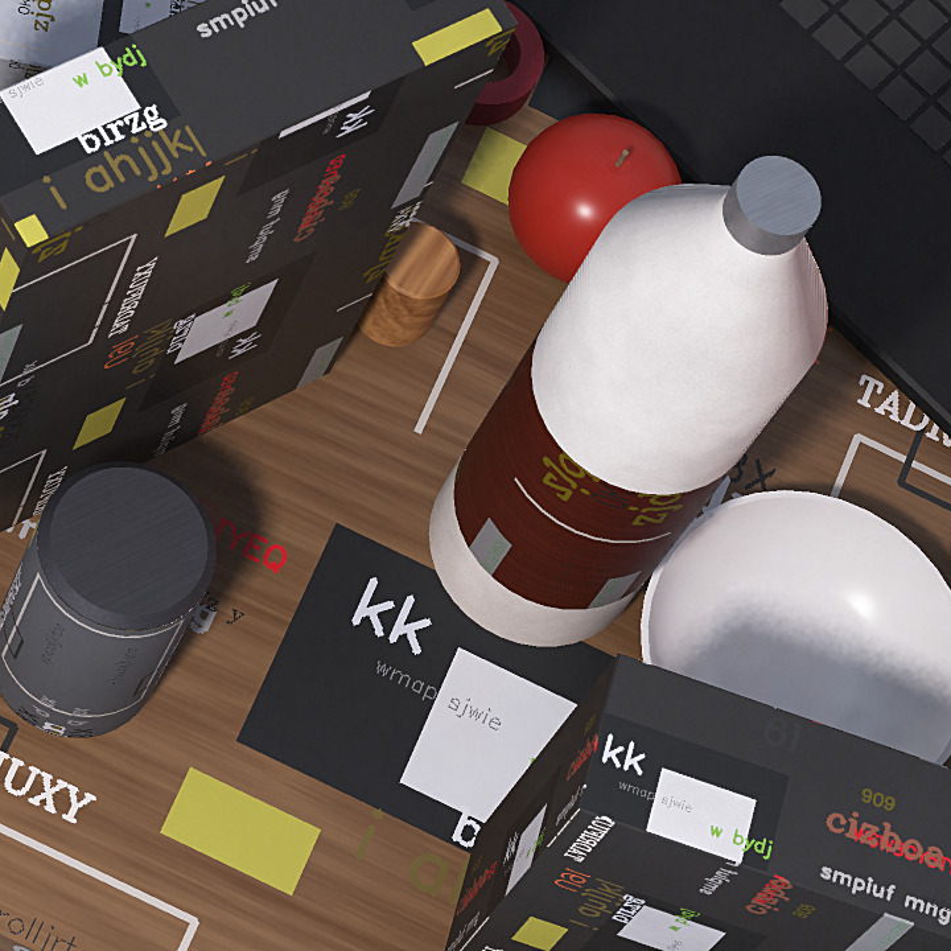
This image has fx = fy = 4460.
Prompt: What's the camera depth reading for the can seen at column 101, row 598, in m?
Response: 1.6 meters or so.

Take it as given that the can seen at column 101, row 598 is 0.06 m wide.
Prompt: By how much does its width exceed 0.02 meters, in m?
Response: It works out to 0.04 meters.

